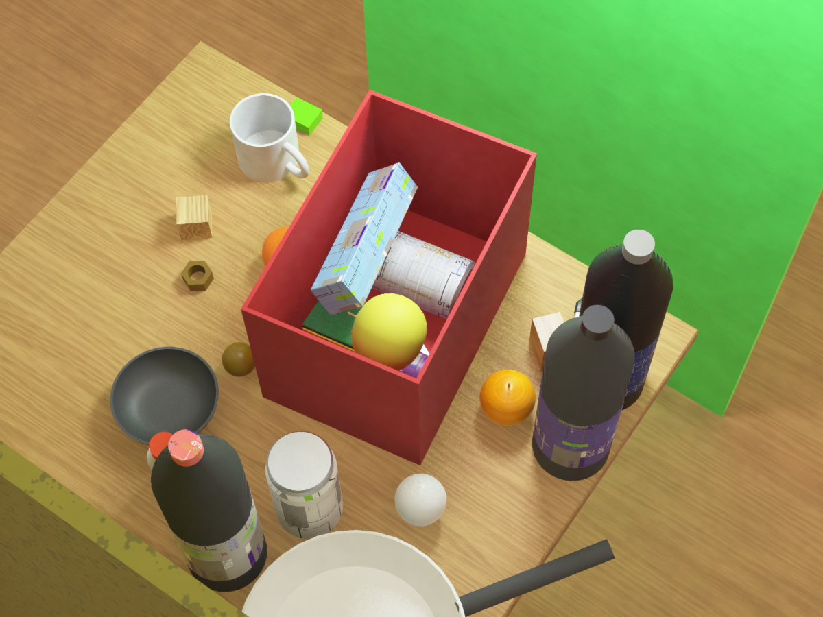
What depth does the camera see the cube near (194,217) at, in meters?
approx. 1.78 metres
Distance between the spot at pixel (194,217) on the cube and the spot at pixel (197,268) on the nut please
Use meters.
approx. 0.06 metres
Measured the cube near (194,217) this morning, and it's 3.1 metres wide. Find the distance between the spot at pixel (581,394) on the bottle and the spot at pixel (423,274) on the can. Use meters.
approx. 0.31 metres
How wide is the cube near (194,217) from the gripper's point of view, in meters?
Roughly 0.04 metres. The 3.1 metres figure must have the wrong number or unit.
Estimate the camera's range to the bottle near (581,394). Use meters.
approx. 1.45 metres
